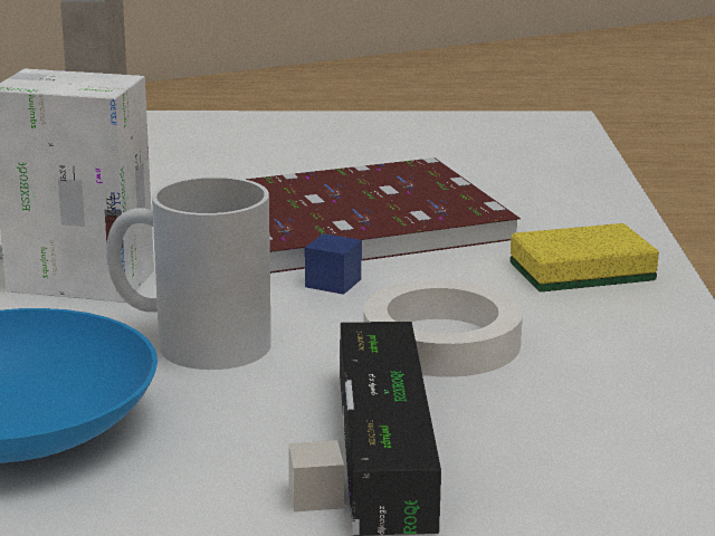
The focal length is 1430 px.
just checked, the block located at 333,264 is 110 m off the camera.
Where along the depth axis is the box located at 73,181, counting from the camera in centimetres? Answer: 101.1 centimeters.
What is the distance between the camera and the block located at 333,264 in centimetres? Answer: It looks closer to 105.2 centimeters, so I'd double-check that 110 m.
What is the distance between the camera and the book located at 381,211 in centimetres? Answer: 117 centimeters.
